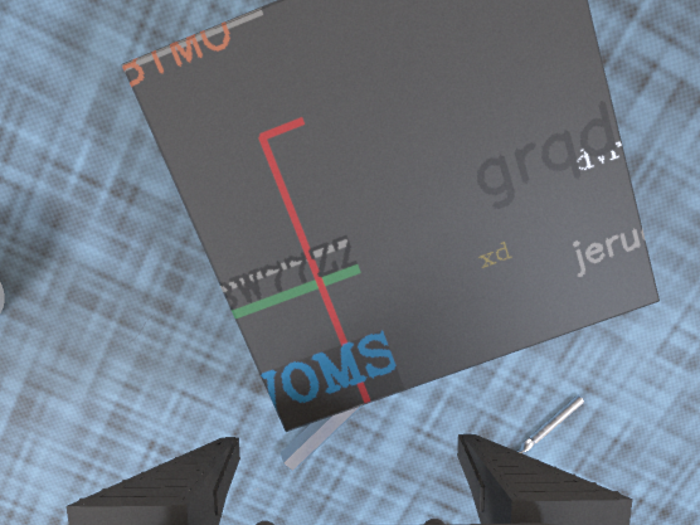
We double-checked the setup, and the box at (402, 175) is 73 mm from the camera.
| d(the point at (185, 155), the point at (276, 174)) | 14 mm |
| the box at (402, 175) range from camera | 73 mm |
